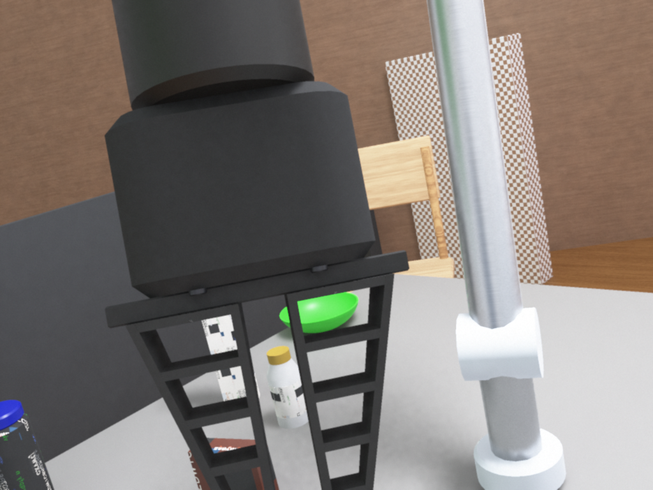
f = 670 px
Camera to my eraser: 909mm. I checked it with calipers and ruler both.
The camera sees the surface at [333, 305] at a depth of 1262mm.
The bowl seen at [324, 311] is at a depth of 1261mm.
